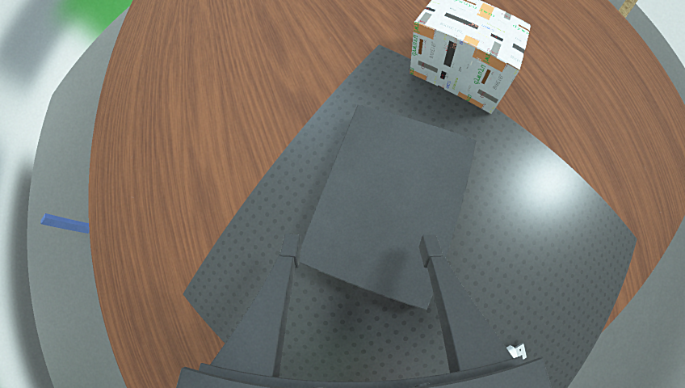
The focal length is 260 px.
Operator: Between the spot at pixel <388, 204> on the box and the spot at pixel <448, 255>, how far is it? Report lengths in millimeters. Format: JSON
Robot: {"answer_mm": 61}
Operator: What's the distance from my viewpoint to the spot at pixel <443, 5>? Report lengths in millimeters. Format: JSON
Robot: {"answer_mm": 156}
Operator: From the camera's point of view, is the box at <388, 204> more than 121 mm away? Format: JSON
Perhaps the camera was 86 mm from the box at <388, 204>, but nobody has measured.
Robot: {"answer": true}
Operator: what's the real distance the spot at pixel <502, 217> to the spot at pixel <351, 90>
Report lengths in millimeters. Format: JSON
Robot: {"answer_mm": 168}
